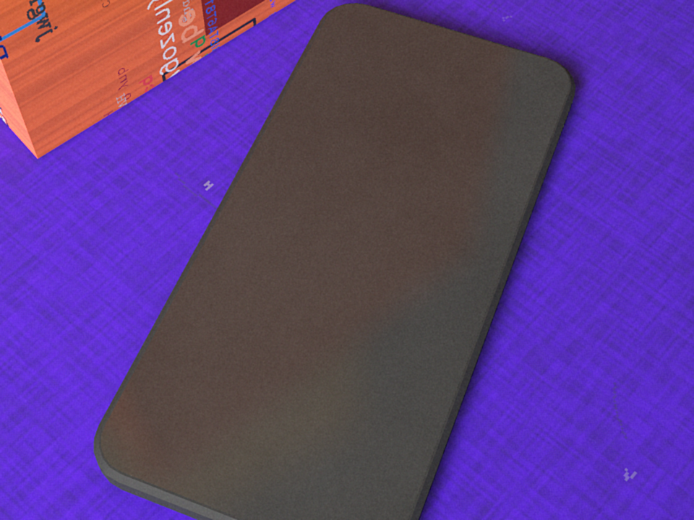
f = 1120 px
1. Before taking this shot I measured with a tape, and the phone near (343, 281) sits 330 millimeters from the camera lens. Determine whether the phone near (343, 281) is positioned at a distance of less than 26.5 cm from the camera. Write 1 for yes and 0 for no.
0
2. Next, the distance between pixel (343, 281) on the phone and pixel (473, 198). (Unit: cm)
5
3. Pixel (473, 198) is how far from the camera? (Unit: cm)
34.6
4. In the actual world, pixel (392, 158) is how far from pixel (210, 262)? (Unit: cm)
6.7
